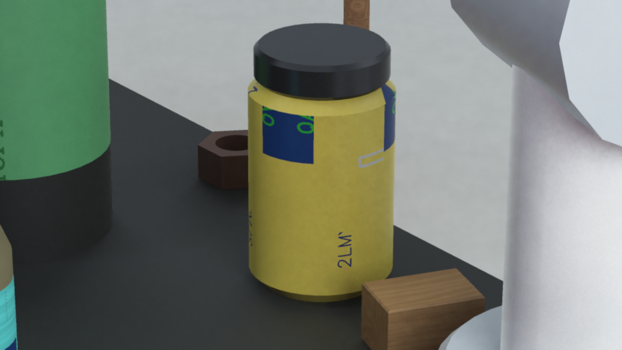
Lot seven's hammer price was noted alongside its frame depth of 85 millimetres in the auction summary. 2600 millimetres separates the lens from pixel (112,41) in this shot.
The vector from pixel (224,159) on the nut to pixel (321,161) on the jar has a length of 108 millimetres.
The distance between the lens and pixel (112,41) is 2600 millimetres.
